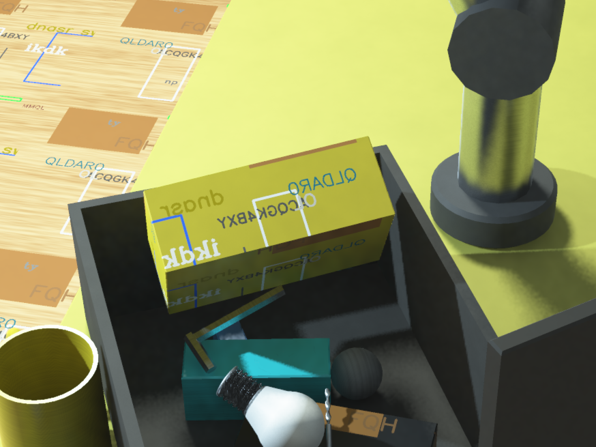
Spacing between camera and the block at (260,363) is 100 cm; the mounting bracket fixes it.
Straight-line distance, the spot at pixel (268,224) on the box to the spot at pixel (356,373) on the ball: 14 cm.
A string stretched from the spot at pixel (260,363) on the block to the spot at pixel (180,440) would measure 8.1 cm.
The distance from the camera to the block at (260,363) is 100 cm.
